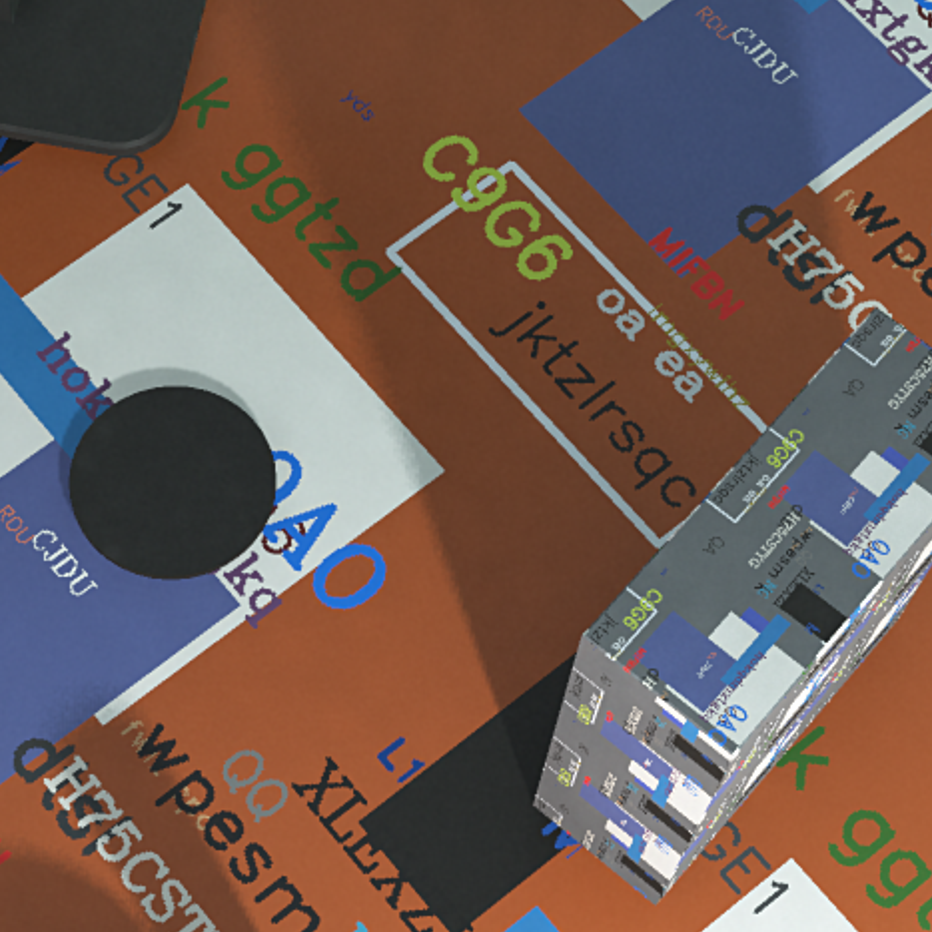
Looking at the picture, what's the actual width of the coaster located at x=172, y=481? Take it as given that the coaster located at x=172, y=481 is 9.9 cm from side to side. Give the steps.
Actual size = 9.9 cm (your figure)
So the width is 9.9 cm.
